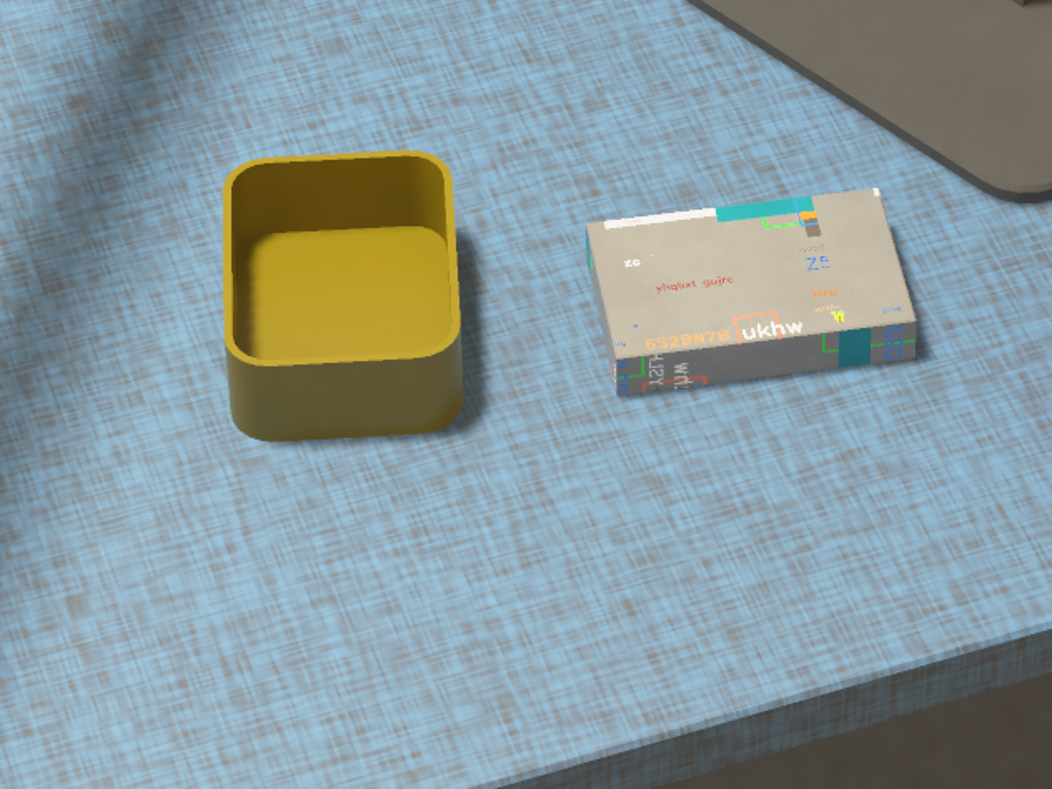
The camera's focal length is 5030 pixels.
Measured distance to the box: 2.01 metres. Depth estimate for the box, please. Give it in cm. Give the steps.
Depth = 201.0 cm (from the question)
Answer: 201.0 cm
